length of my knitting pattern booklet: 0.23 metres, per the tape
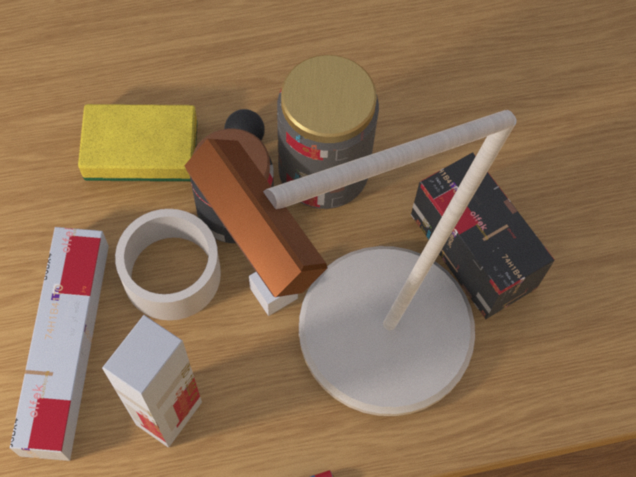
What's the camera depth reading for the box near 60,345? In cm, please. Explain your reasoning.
Actual size ≈ 20.7 cm
Edges: (39, 458), (80, 229)
Apparent size = sqrt((80 - 39)^2 + (458 - 229)^2) = 233 px
Focal length ≈ 1010 px
Distance = focal length * actual size / apparent size = 1010 * 20.7 / 233 = 89.7 cm
